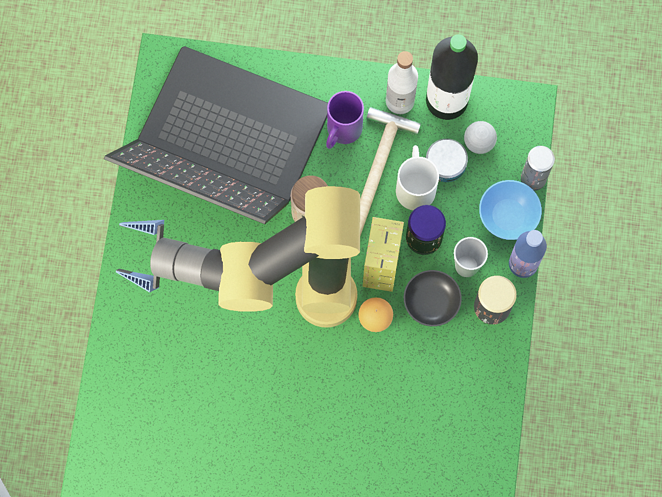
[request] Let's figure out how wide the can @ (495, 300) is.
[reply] about 0.07 m
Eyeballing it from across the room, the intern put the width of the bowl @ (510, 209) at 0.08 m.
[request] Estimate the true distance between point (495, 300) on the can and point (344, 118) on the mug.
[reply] about 0.51 m
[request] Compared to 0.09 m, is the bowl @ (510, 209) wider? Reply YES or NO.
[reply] YES
